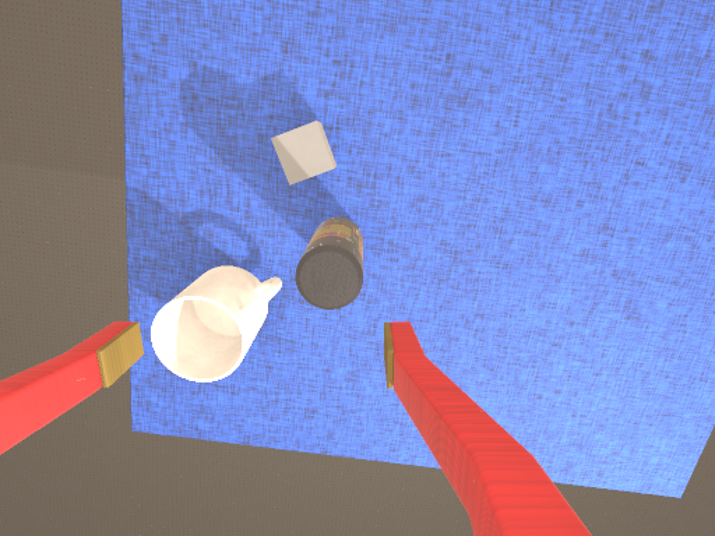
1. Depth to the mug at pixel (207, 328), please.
Approx. 18.4 inches.
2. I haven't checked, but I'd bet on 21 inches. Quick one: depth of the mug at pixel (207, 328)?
Approx. 18.4 inches.
